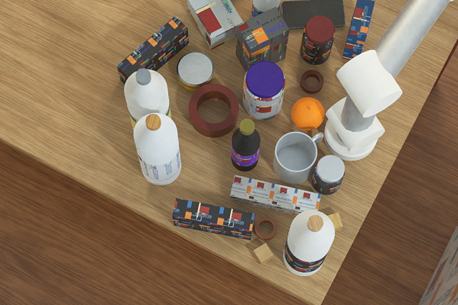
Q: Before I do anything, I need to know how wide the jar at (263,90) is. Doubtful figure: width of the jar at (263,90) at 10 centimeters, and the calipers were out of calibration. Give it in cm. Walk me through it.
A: Depth: about 230.8 cm
Edge pixels: (243, 89), (283, 91)
Size in the image = sqrt((283 - 243)^2 + (91 - 89)^2) = 40 px
Focal length: about 1080 px
Physical size = depth * size in the image / focal length = 230.8 * 40 / 1080 = 8.5 cm
